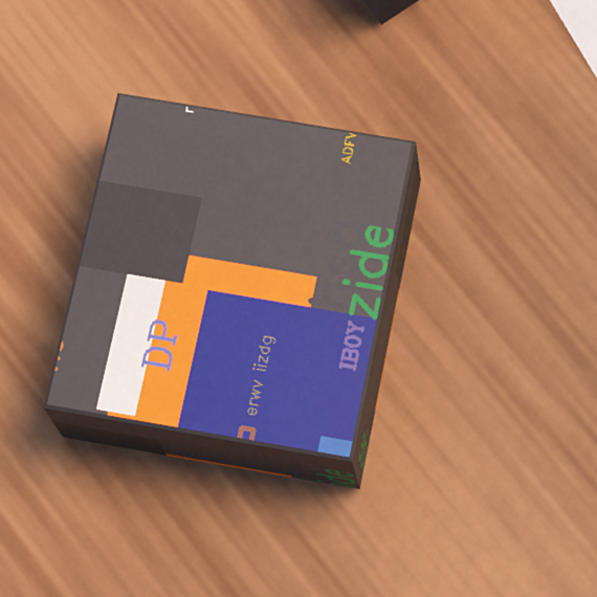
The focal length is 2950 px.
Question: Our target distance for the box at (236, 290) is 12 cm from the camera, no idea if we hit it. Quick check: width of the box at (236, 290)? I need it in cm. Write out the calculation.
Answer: Distance from the camera ≈ 70.2 cm
Edge pixels: (79, 257), (392, 319)
Size in pixels = √((392 - 79)² + (319 - 257)²) = 319 px
Real size = distance from the camera × size in pixels / focal length = 70.2 × 319 / 2950 = 7.6 cm
